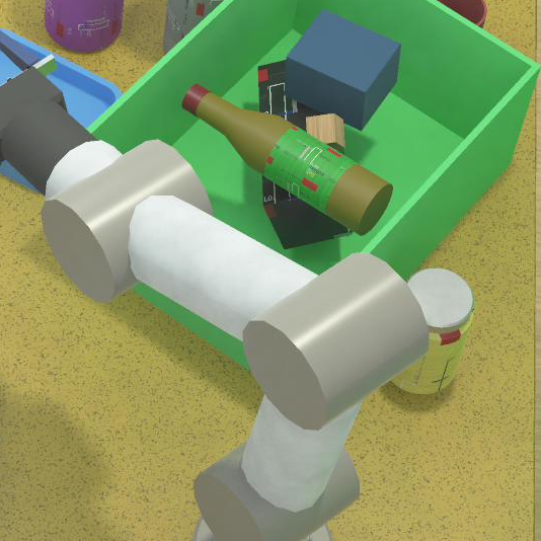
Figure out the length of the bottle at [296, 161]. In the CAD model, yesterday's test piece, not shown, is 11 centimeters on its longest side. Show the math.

Depth ~ 239.2 cm
Edge pixels: (187, 93), (382, 213)
Size in pixels = sqrt((382 - 187)**2 + (213 - 93)**2) = 229 px
Focal length ~ 2390 px
True size = depth * size in pixels / focal length = 239.2 * 229 / 2390 = 22.9 cm
